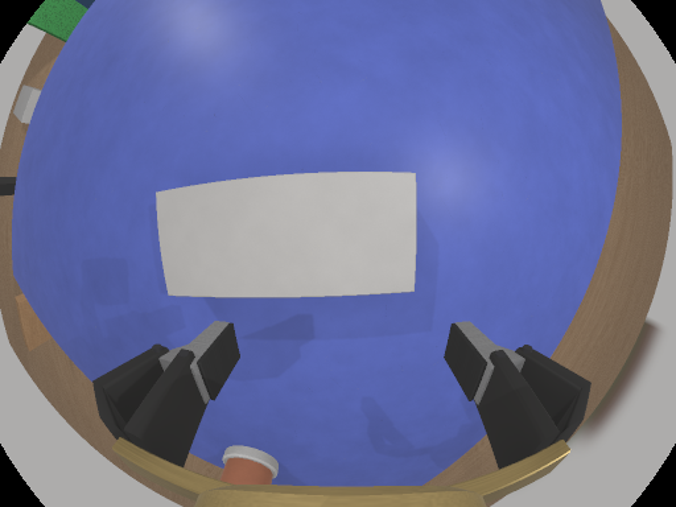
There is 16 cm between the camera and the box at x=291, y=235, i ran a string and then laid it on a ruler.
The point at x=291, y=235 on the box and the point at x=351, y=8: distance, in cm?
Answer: Approx. 25.1 cm.
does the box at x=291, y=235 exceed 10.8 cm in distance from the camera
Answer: Yes.
